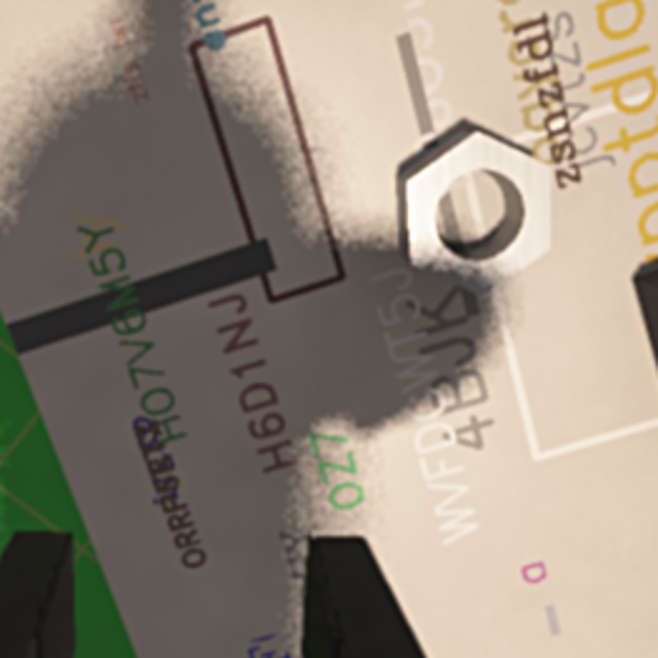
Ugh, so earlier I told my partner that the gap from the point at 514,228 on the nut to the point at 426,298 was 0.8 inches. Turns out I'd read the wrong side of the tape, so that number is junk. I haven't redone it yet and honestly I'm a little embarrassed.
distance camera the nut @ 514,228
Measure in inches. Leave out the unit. 9
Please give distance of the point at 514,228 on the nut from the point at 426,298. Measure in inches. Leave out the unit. 1.1
